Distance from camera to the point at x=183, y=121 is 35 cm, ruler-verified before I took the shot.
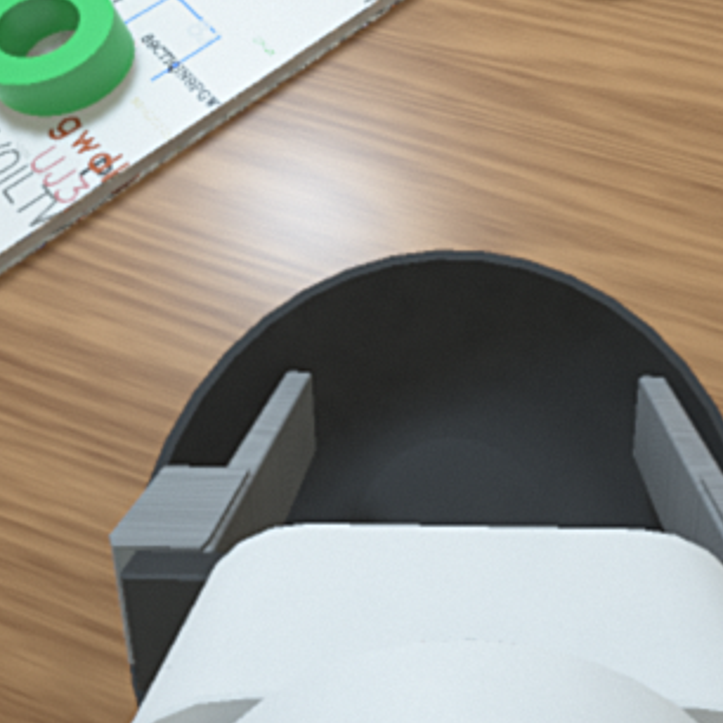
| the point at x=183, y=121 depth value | 35 cm |
